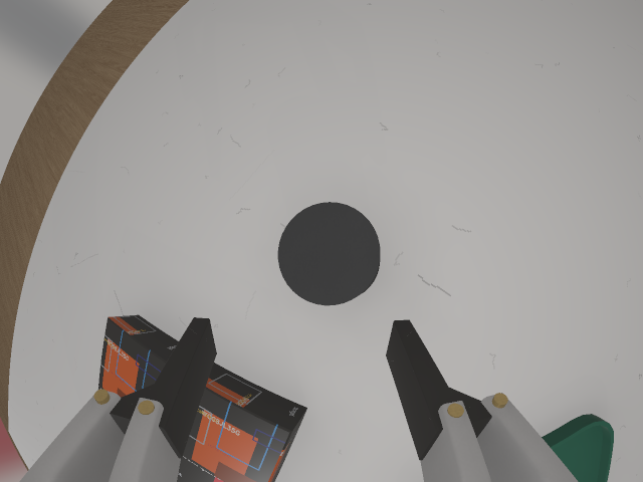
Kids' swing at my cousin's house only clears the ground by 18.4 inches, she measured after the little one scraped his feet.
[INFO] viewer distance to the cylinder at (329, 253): 4.2 inches.
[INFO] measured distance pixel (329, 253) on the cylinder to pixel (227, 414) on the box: 3.4 inches.
